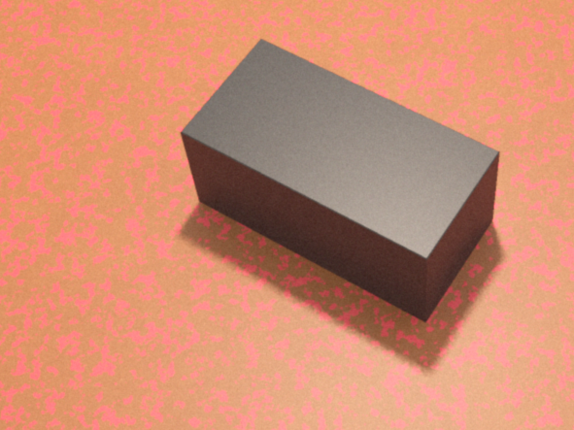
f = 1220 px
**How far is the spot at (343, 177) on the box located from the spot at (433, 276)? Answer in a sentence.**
It comes to 3.7 inches.

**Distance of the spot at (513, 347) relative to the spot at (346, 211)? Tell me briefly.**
Close to 6.5 inches.

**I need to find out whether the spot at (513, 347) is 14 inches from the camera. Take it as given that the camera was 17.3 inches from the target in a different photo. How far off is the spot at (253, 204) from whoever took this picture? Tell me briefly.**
36.3 inches, roughly.

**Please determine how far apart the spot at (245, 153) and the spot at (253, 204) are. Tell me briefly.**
Roughly 2.1 inches in a straight line.

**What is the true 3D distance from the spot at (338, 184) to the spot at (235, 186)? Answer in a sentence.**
The distance is about 3.6 inches.

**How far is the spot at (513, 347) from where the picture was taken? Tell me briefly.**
Depth: 35 inches.

